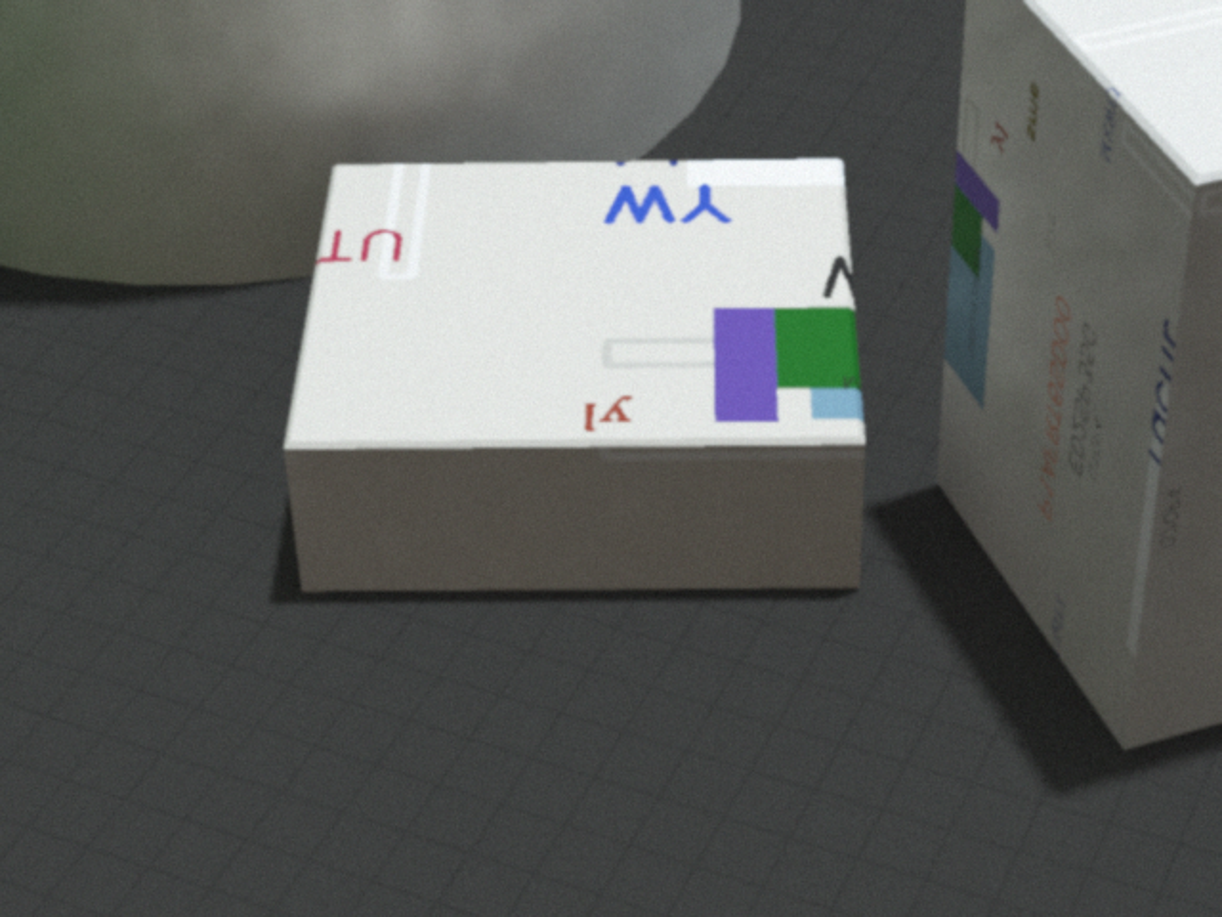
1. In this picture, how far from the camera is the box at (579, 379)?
0.414 m
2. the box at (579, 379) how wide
0.083 m
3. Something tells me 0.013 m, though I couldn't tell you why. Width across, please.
0.083 m
